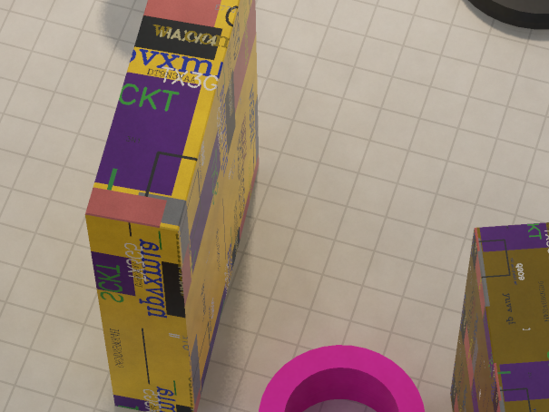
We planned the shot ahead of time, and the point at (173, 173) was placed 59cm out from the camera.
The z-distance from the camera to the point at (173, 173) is 59cm.
